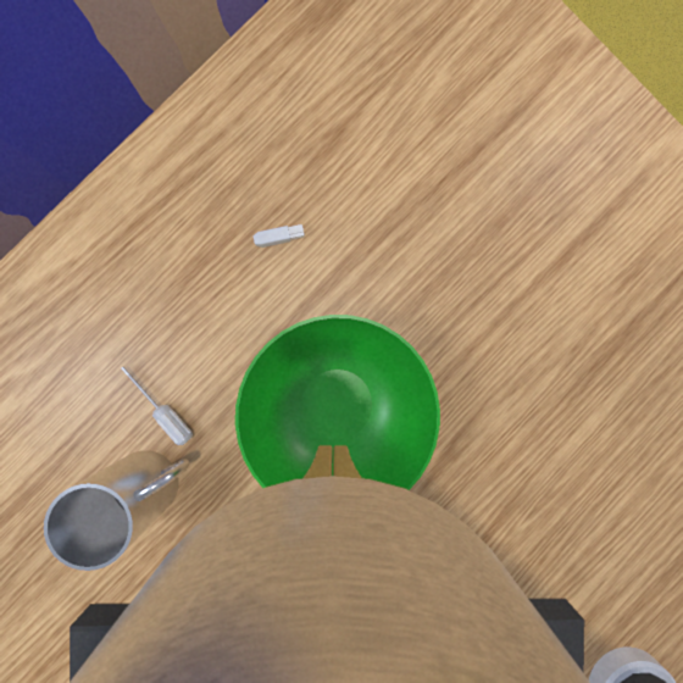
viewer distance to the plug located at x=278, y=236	36 cm
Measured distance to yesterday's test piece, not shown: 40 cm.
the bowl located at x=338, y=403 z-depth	37 cm
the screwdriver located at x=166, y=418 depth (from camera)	35 cm
